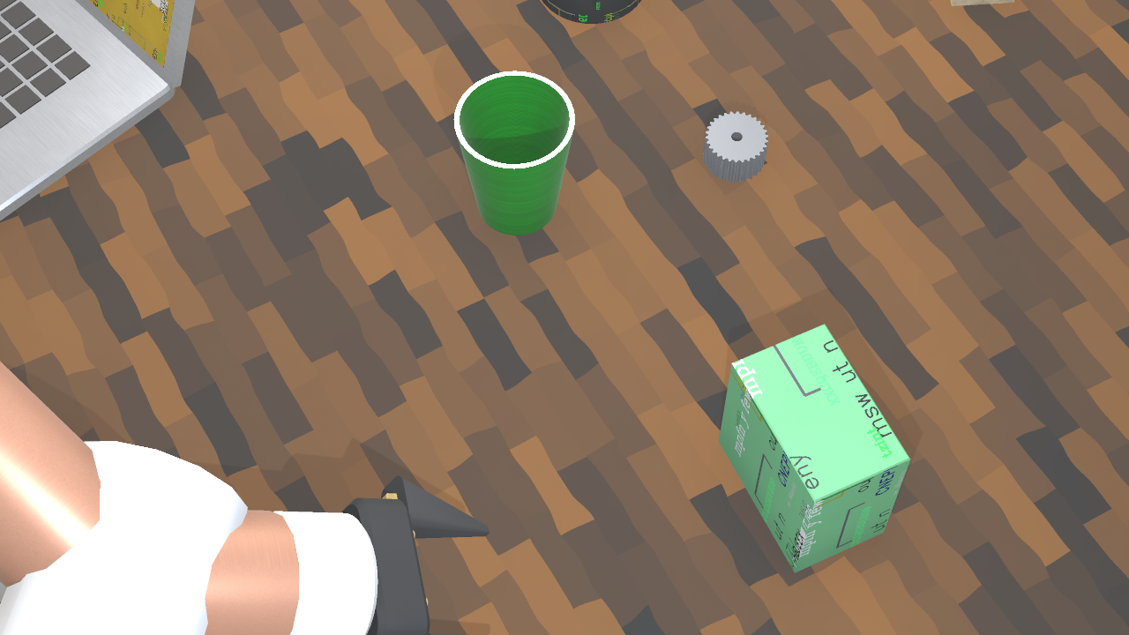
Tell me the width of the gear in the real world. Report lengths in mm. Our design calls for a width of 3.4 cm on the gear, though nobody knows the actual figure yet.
37 mm
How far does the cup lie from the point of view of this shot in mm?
1117 mm
